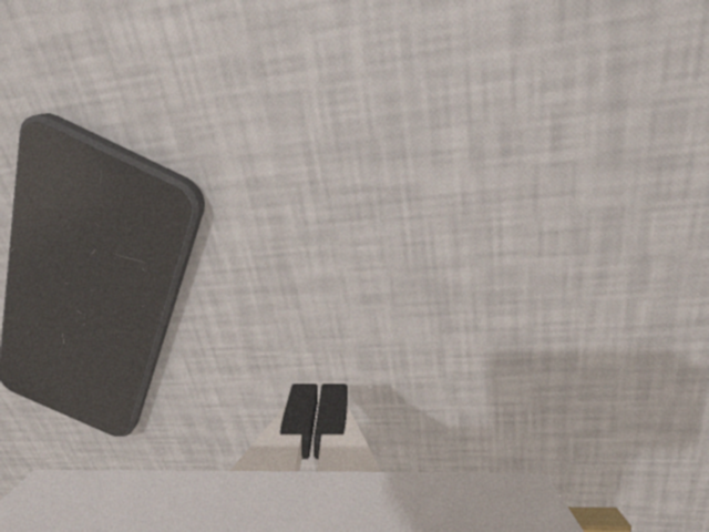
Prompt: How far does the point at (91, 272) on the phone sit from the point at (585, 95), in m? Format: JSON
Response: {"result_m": 0.188}

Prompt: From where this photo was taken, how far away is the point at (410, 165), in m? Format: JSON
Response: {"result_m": 0.157}

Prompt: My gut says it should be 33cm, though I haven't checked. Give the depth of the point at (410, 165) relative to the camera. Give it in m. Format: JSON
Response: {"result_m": 0.157}

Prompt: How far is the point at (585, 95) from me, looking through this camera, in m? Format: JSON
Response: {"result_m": 0.141}

